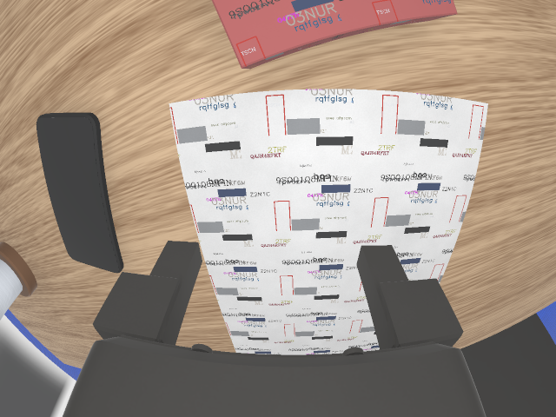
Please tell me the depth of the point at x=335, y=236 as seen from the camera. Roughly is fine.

0.18 m.

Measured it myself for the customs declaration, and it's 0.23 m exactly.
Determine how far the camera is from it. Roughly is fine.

0.23 m.

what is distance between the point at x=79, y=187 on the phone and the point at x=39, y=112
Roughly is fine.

0.09 m.

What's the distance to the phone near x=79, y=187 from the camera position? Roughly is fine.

0.2 m.

